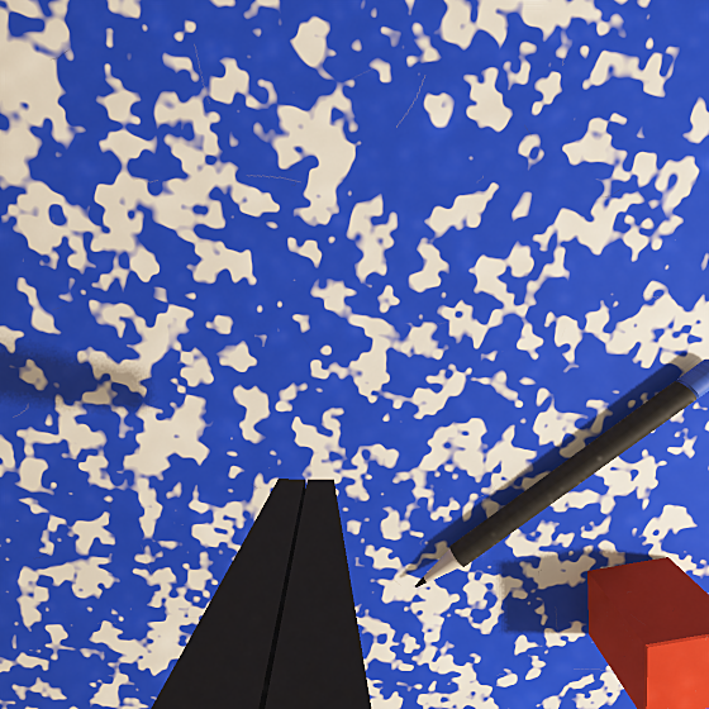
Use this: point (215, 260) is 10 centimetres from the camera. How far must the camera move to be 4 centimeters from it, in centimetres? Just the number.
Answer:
6
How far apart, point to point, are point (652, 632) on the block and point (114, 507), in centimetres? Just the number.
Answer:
14.8
